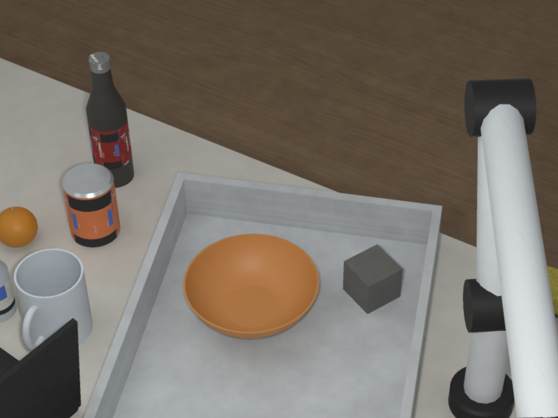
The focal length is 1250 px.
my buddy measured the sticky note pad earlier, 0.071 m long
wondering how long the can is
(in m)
0.13 m.
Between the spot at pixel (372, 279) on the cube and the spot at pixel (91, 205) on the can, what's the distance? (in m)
0.42 m.
